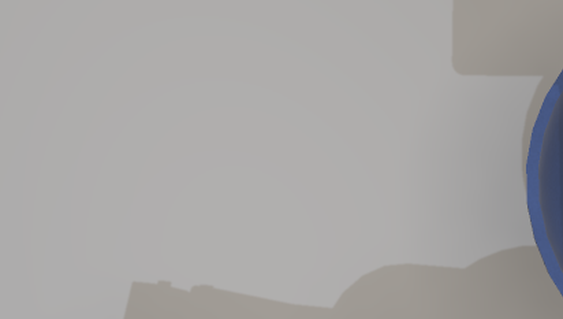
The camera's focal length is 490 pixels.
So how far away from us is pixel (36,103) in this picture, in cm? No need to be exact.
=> Approximately 19 cm
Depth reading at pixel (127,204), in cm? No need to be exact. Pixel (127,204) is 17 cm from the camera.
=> 17 cm
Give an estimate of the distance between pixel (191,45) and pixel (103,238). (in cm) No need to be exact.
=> Approximately 8 cm
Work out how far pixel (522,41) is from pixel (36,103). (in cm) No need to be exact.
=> Approximately 17 cm
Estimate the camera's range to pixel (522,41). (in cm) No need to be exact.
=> Approximately 18 cm
